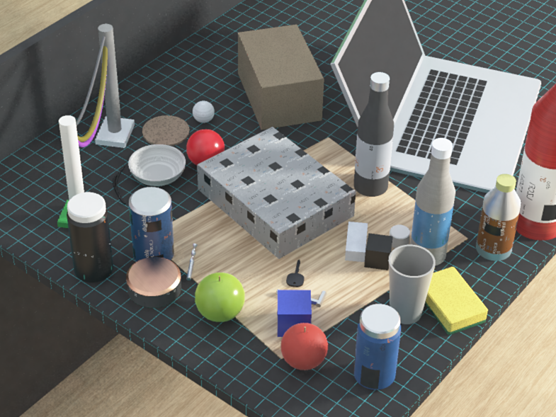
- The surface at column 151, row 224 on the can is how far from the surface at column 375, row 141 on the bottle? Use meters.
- 0.4 m
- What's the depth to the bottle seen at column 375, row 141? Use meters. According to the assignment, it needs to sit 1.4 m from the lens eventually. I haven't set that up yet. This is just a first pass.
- 2.04 m
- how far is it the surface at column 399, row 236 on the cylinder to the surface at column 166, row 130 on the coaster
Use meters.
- 0.5 m
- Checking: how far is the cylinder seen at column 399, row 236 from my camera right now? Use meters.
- 2.01 m
